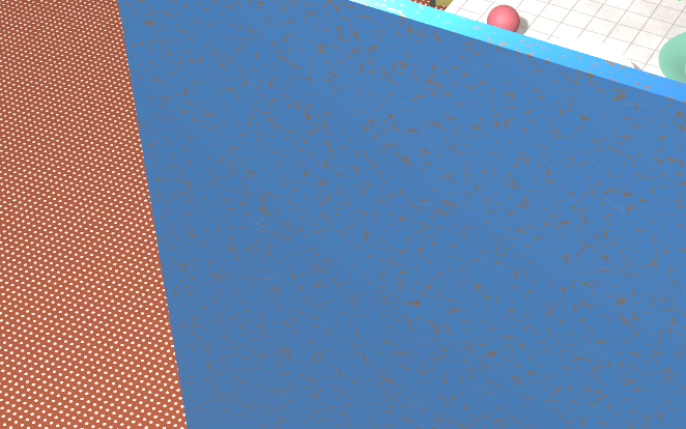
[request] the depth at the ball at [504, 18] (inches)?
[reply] 67.8 inches.
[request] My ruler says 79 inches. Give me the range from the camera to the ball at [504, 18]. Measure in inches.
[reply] 79 inches.
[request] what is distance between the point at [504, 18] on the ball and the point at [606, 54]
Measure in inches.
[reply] 6 inches.
